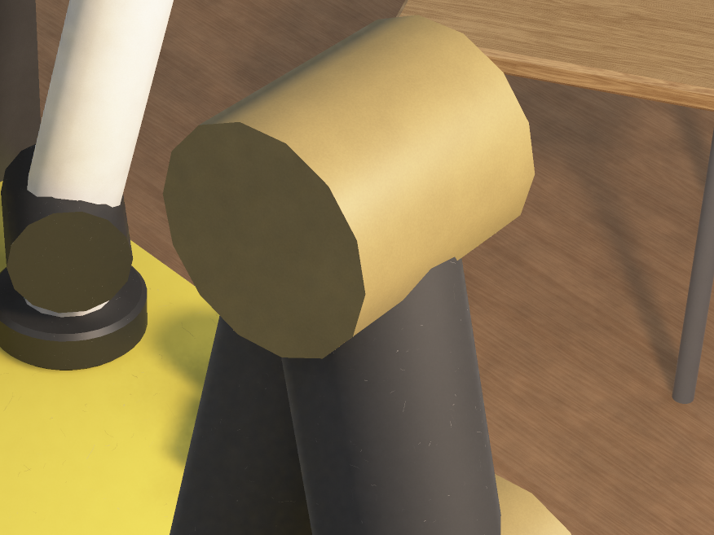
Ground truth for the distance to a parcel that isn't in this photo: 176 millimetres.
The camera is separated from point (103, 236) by 1737 millimetres.
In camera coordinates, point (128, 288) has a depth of 1826 millimetres.
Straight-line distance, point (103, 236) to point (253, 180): 937 millimetres.
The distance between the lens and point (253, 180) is 812 millimetres.
